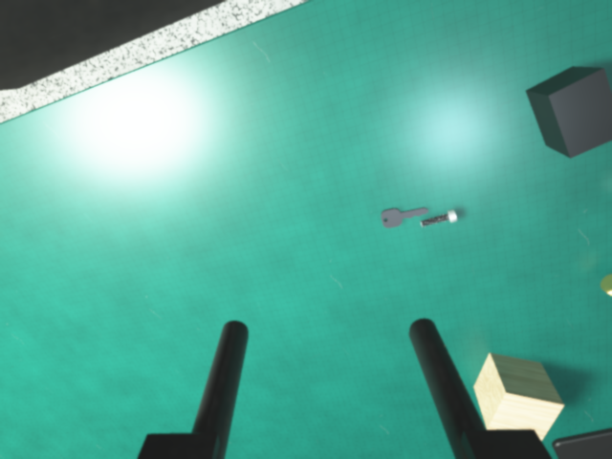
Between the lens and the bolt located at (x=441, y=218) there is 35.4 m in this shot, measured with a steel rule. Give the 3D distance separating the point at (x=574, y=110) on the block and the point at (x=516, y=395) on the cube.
About 27.5 centimeters
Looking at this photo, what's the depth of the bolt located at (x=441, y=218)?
It looks closer to 35.4 centimeters, so I'd double-check that 35.4 m.
